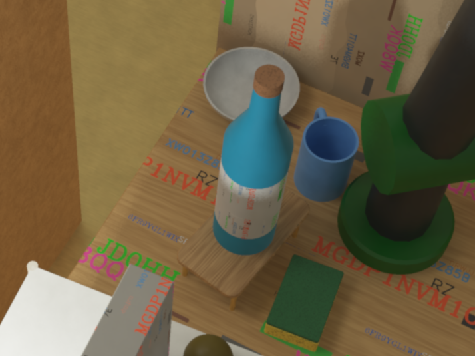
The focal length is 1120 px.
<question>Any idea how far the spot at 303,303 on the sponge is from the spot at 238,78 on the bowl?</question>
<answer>Approximately 0.36 metres</answer>
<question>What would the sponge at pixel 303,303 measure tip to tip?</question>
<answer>Approximately 0.11 metres</answer>
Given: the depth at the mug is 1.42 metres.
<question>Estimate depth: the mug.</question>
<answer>1.42 metres</answer>
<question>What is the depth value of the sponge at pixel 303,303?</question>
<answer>Approximately 1.3 metres</answer>
